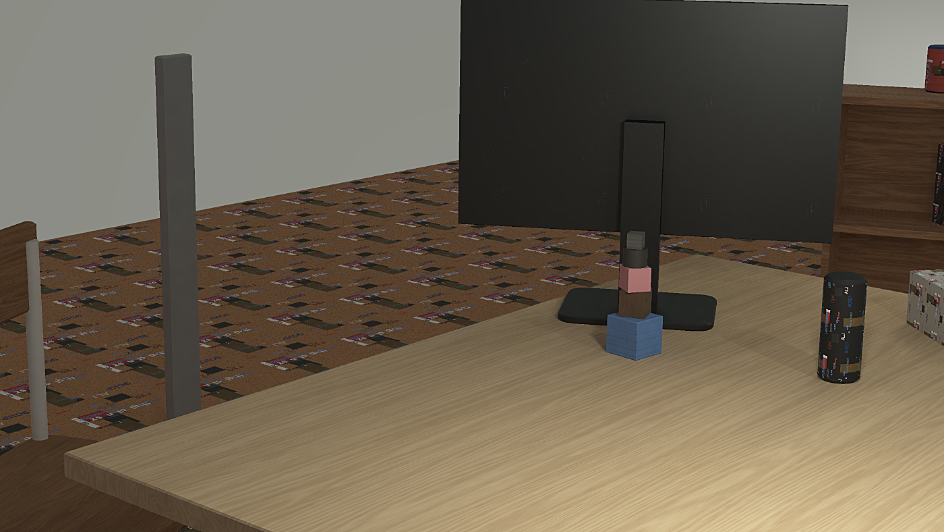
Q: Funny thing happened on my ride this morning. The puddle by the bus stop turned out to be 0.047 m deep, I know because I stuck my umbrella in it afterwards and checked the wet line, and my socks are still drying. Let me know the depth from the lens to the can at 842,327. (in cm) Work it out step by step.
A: Physical size: about 5.2 cm
Edges: (821, 326), (863, 329)
Size in the image = sqrt((863 - 821)^2 + (329 - 326)^2) = 42 px
Focal length: about 1620 px
Depth = focal length * physical size / size in the image = 1620 * 5.2 / 42 = 200.6 cm
